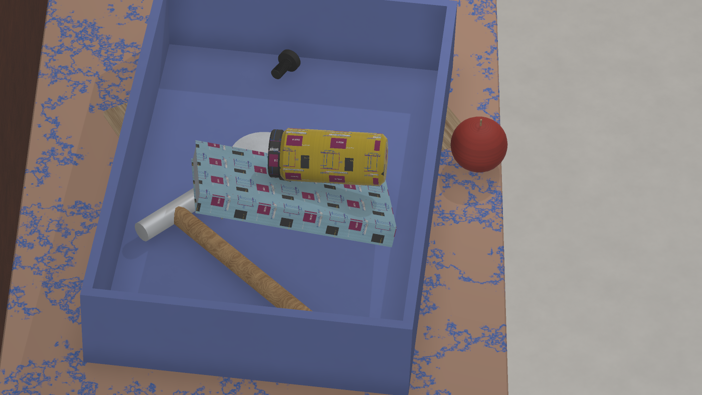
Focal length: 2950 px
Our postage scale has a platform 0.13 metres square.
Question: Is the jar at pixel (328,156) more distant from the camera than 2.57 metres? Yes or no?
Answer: yes

